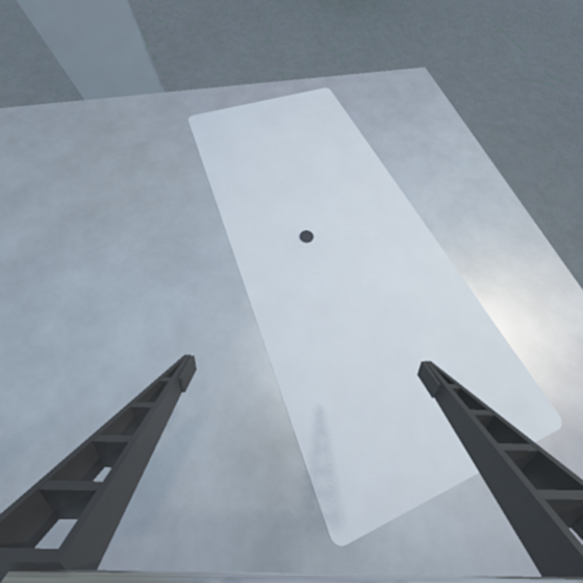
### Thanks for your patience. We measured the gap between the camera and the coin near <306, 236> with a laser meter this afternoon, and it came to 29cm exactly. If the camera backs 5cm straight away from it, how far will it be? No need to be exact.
It works out to 34cm.

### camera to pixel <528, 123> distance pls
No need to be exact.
Depth: 132cm.

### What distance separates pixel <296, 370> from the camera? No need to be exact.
23cm from the camera.

